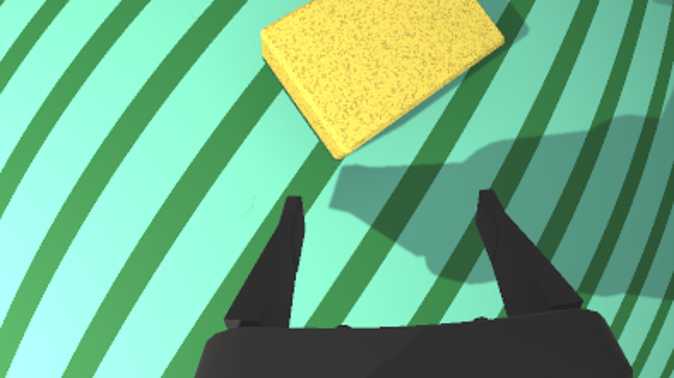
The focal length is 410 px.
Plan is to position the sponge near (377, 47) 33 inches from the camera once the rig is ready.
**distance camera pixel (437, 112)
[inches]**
8.8 inches

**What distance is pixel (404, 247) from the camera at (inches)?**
8.6 inches

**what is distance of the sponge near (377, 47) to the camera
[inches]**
7.2 inches

